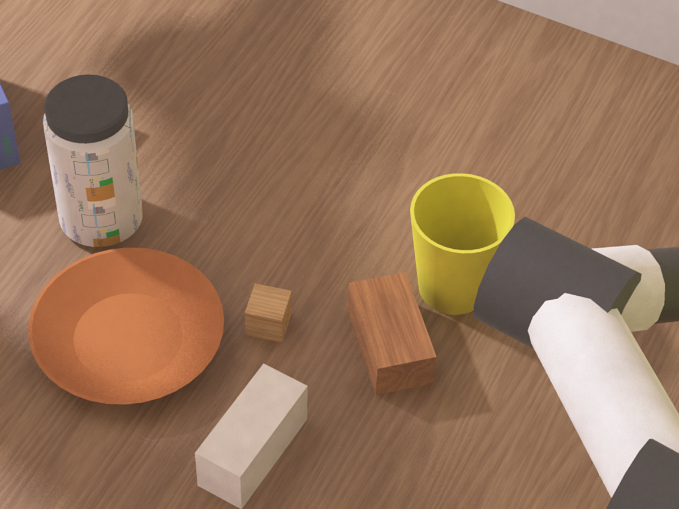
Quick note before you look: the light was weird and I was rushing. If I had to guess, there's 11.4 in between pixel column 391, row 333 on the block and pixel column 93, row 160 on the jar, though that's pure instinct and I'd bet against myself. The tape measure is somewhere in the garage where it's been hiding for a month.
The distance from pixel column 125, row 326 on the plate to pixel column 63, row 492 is 6.4 in.
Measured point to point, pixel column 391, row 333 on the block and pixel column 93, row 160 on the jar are 11 in apart.
